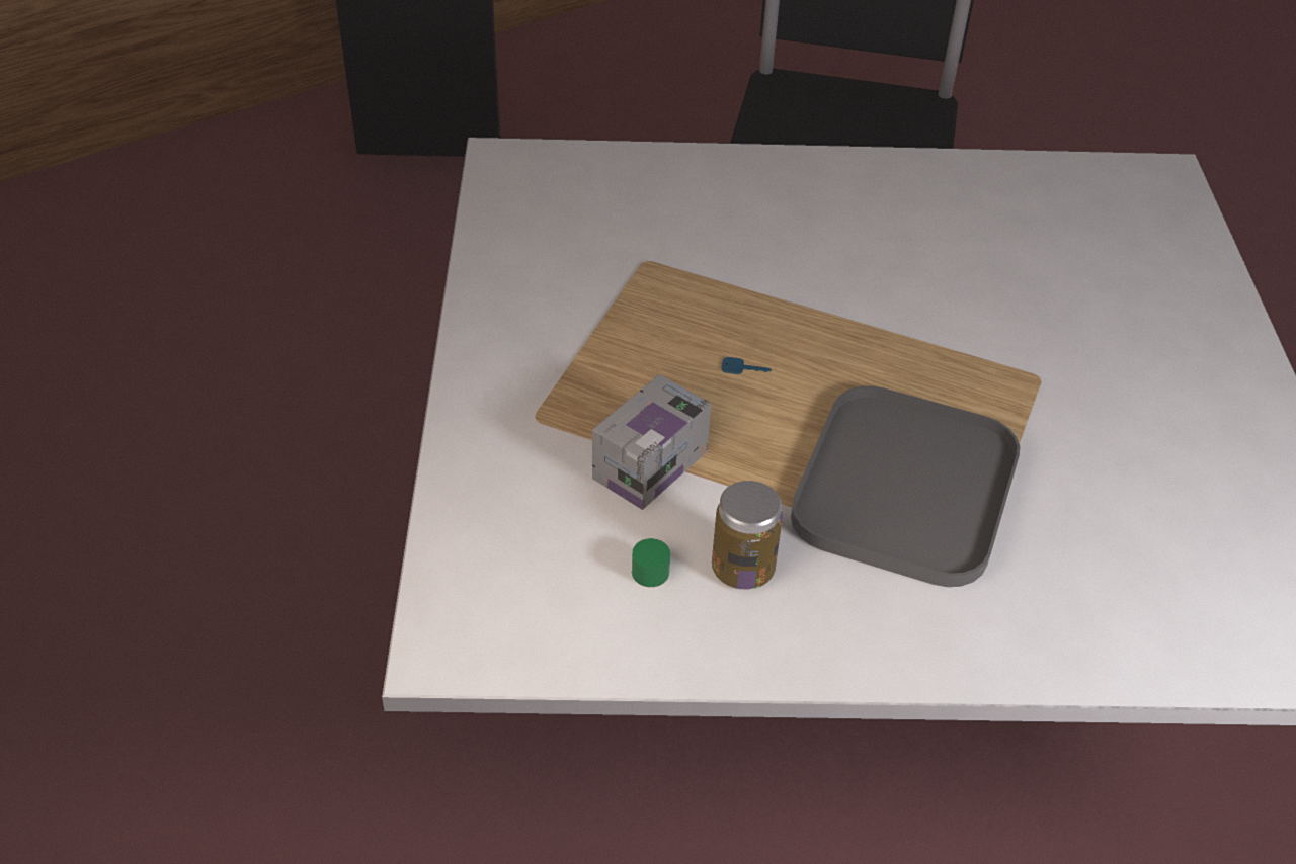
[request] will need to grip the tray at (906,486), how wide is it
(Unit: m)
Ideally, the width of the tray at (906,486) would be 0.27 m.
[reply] 0.22
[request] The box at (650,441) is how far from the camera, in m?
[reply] 1.55
